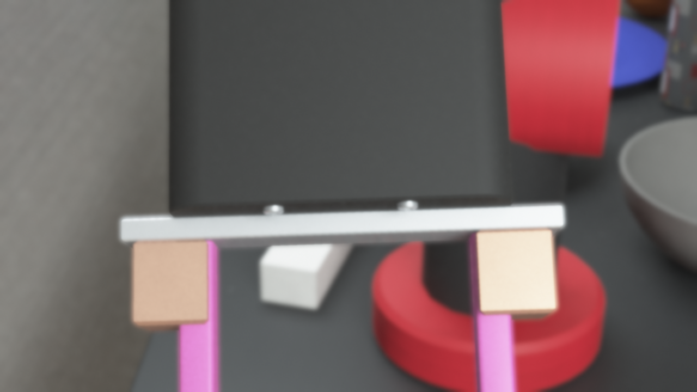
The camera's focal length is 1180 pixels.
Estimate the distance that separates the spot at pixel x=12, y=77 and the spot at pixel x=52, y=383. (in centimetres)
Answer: approximately 26.6 centimetres
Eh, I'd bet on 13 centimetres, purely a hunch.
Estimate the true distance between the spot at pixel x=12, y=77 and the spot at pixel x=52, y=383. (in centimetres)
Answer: approximately 26.6 centimetres
